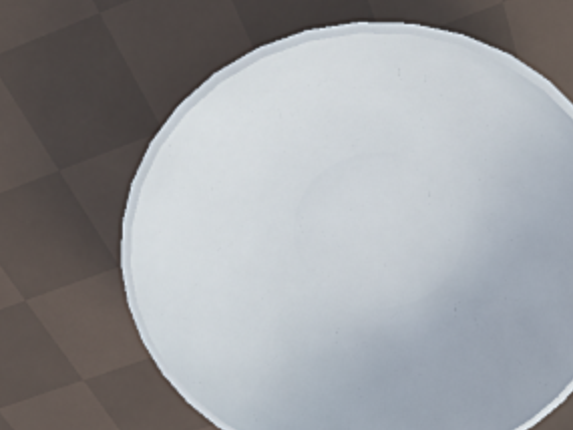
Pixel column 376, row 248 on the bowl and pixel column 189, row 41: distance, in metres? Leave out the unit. 0.105
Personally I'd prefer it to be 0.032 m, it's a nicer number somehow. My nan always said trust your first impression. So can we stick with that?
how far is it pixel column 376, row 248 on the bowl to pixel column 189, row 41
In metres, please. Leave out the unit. 0.105
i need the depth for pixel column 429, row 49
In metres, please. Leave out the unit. 0.202
